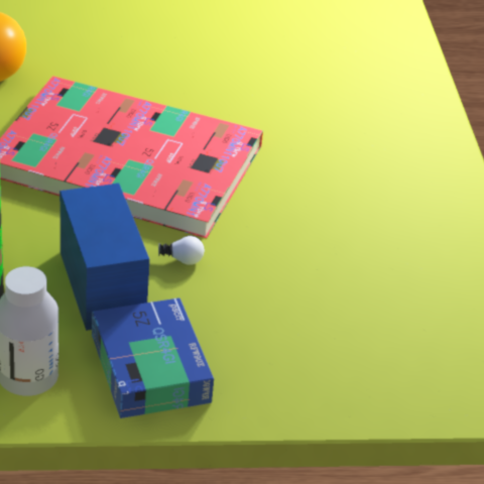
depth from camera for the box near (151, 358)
approx. 43 inches
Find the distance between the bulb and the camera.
approx. 47.4 inches
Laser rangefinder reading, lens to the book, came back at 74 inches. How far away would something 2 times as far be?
148 inches
